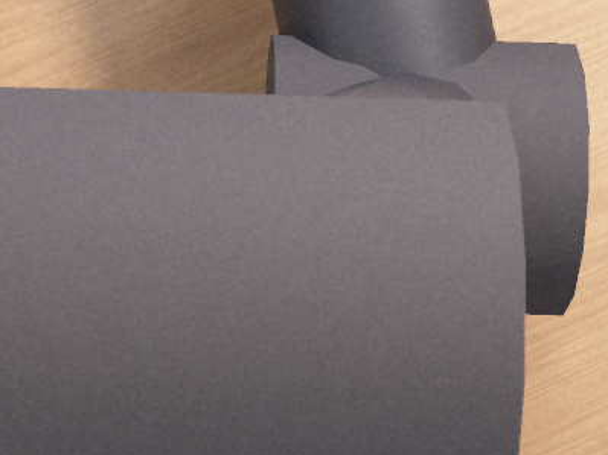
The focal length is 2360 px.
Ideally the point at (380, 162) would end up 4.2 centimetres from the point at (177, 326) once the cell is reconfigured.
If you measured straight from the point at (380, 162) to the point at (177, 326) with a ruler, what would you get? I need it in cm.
3.7
